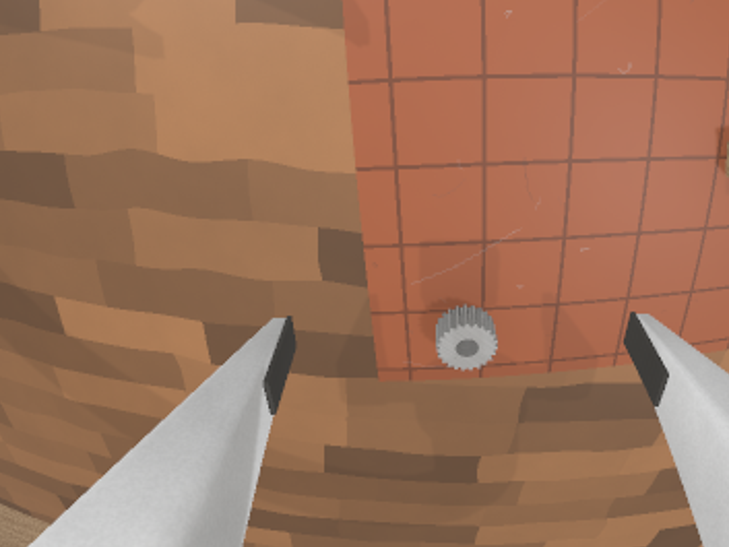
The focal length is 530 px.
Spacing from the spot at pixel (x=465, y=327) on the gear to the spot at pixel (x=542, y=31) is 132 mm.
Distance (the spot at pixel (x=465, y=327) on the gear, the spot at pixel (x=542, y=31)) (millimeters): 132
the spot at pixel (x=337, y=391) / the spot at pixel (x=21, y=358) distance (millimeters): 221
